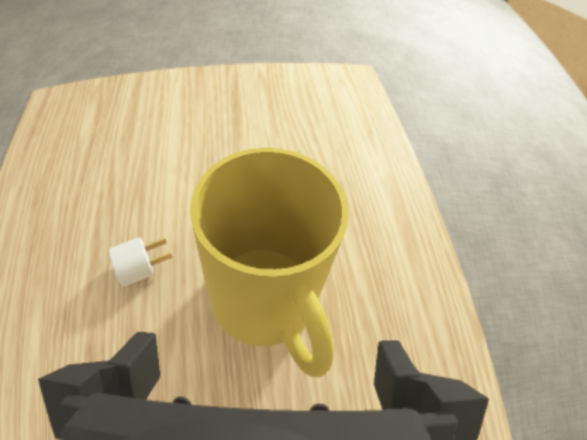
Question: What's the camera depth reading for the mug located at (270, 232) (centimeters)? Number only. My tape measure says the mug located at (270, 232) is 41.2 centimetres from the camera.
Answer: 41.2

